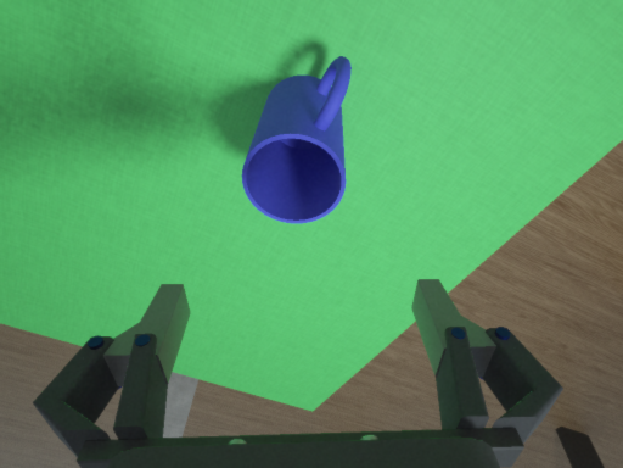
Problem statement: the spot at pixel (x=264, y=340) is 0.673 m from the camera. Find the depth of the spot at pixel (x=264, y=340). 0.673 m
